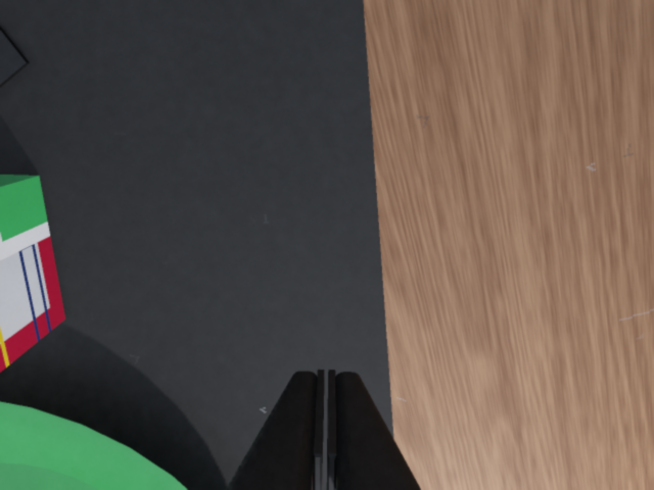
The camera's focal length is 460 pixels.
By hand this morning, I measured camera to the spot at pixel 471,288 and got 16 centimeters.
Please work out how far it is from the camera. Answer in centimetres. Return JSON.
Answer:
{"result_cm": 16}
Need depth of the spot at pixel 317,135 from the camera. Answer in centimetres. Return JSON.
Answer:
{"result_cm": 15}
